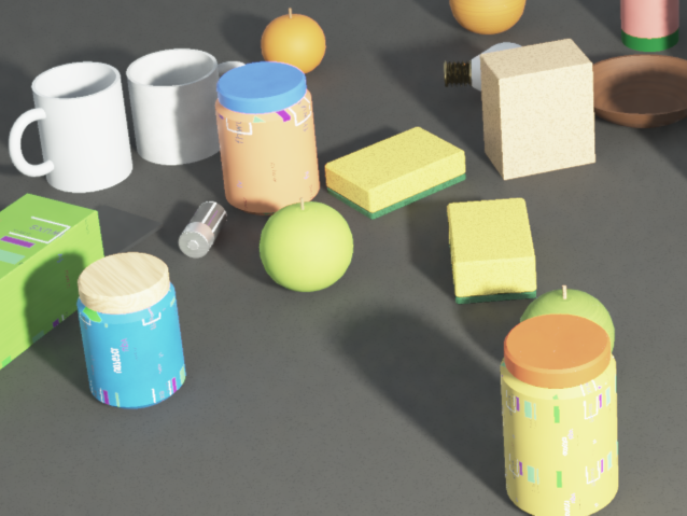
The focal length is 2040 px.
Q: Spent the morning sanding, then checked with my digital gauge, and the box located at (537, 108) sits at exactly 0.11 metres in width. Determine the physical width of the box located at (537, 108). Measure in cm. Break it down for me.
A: Physical size = 11.0 cm (from the question)
So the width is 11.0 cm.
